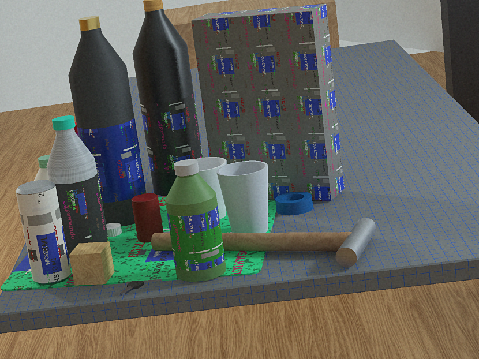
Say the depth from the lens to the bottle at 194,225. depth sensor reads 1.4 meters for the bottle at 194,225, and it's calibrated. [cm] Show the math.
Depth ≈ 140.0 cm, as given
No estimate is needed, so the answer is 140.0 cm.
